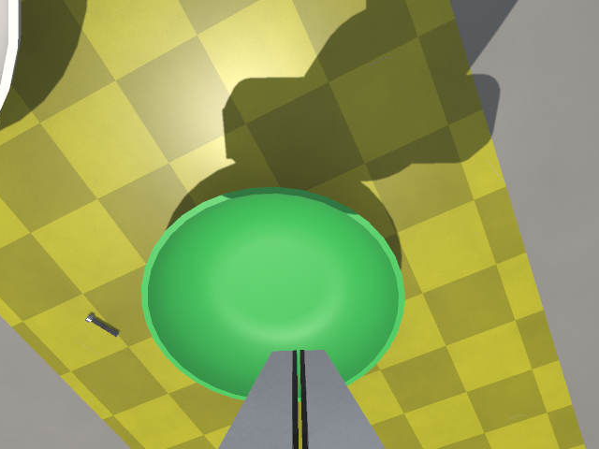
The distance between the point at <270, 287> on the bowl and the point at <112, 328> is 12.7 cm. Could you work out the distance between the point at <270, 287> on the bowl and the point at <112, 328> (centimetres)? 12.7 cm
